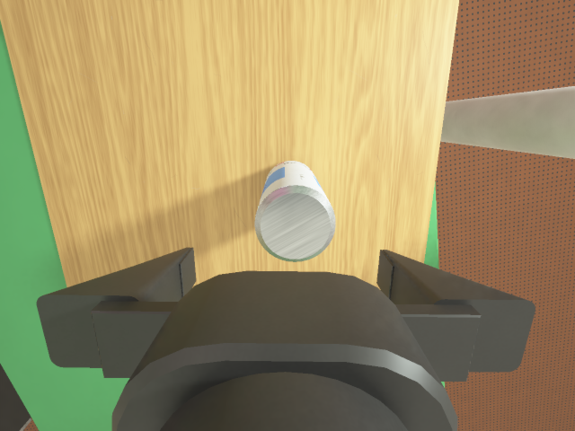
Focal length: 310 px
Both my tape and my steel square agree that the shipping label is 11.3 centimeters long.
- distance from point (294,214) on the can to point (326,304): 13 centimeters
